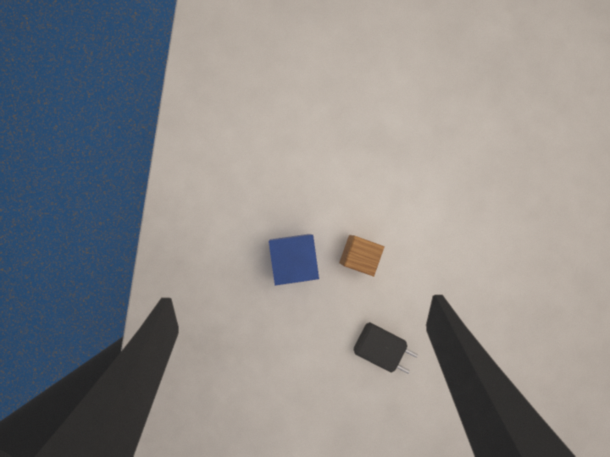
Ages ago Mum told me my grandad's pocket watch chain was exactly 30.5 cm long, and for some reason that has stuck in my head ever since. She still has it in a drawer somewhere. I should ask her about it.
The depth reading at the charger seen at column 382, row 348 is 36.5 cm.
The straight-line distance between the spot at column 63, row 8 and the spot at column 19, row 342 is 96.3 cm.
